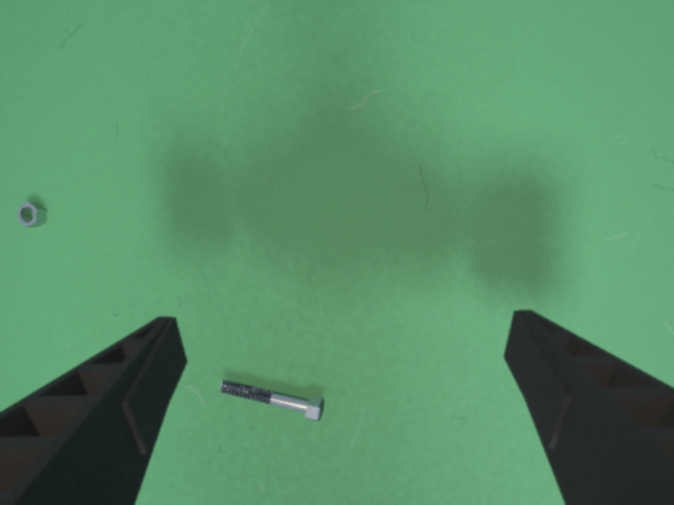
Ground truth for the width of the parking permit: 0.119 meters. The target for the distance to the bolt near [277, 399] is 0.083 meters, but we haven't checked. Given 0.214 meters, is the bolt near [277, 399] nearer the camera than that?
Yes
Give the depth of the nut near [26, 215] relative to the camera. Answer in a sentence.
The nut near [26, 215] sits about 0.178 meters away.
